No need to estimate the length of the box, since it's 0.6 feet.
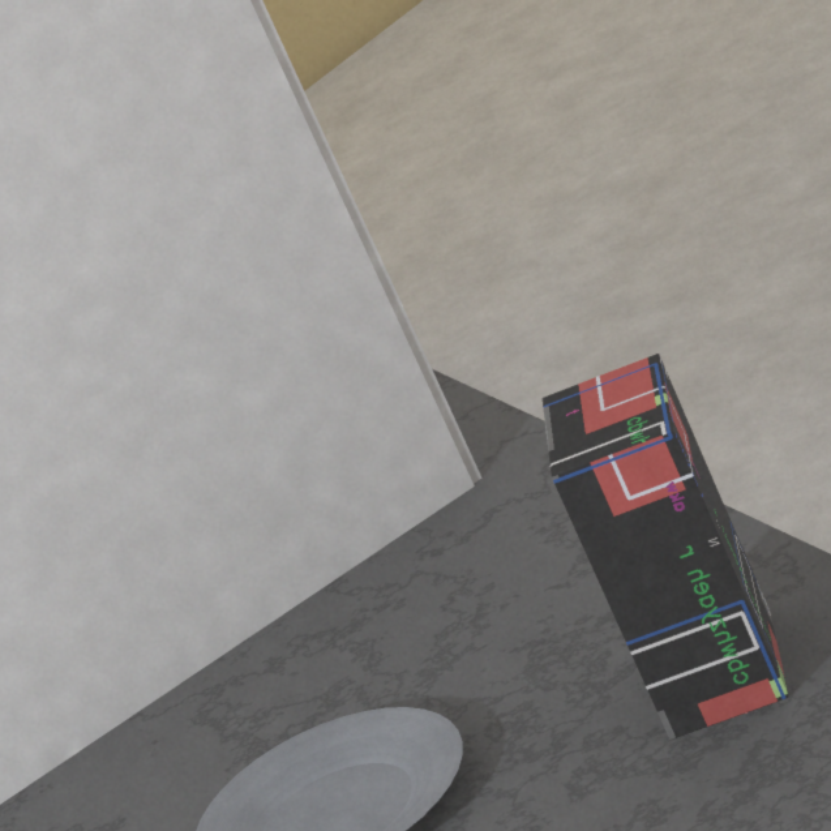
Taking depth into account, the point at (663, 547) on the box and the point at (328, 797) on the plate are 0.8 feet apart.
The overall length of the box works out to 0.6 feet.
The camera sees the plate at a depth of 6.6 feet.
